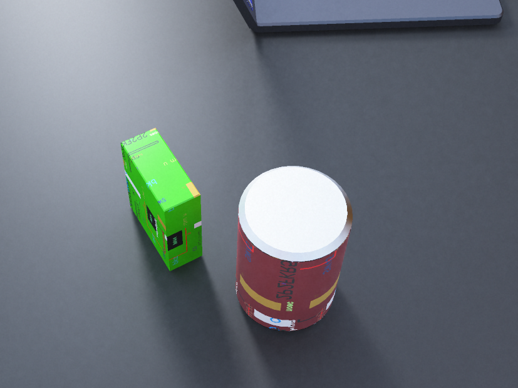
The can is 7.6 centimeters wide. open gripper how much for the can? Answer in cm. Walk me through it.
Physical size ≈ 7.6 cm (as stated)
So the width is 7.6 cm.
